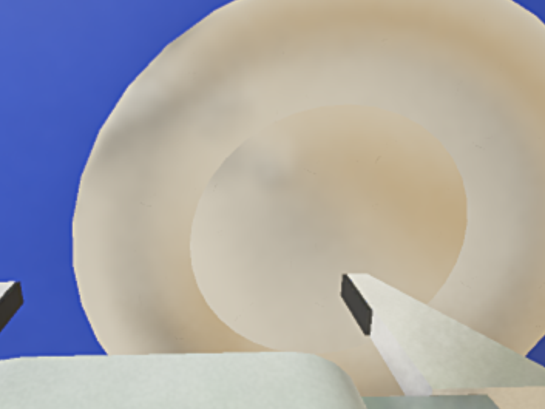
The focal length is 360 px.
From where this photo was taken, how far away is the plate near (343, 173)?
roughly 17 cm
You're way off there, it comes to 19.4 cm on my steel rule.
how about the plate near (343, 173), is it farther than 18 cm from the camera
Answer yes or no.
yes
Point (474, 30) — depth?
roughly 16.5 cm
